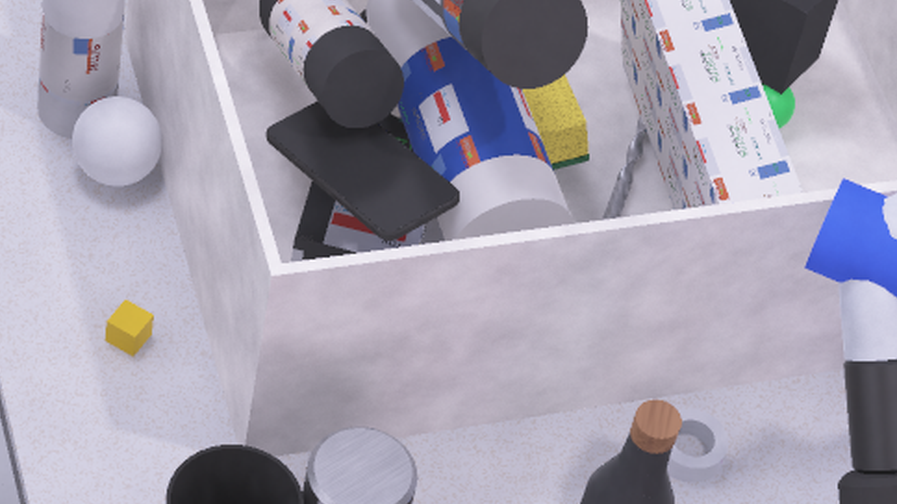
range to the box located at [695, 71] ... 2.07 m
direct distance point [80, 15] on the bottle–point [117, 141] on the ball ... 0.1 m
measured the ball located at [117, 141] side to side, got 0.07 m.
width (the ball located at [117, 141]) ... 0.07 m
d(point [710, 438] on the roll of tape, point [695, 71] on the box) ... 0.29 m
